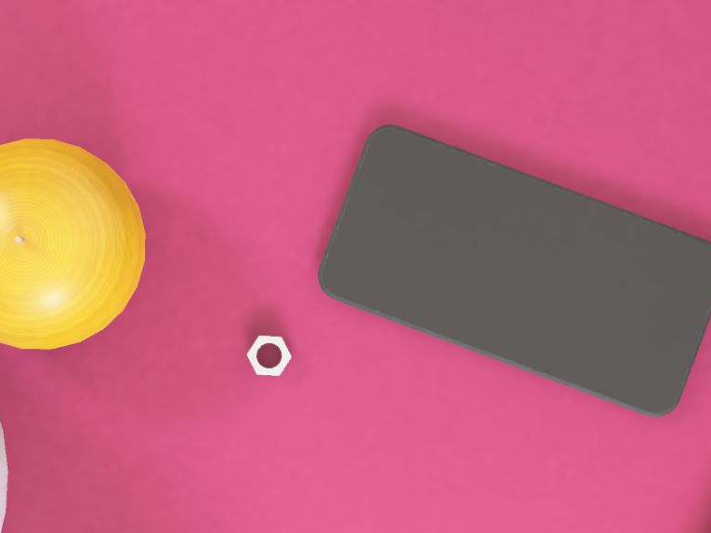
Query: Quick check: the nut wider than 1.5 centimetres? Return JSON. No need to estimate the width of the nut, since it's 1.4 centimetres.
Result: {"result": false}
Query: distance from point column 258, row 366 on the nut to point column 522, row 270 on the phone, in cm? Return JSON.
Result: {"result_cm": 10.2}
